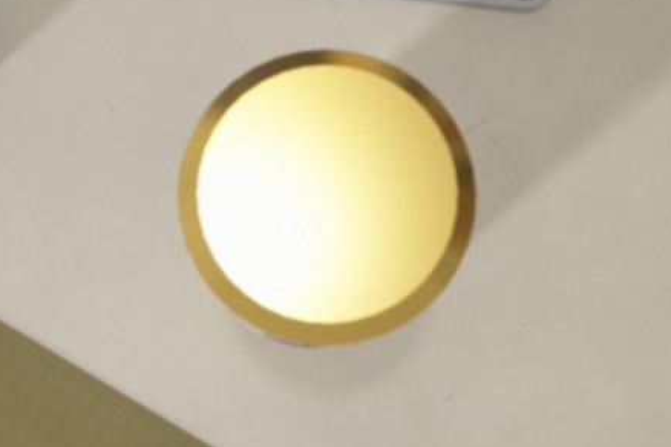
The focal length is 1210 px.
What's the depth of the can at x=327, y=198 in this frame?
21 cm
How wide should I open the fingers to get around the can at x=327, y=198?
5.2 cm
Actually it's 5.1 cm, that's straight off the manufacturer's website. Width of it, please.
5.1 cm
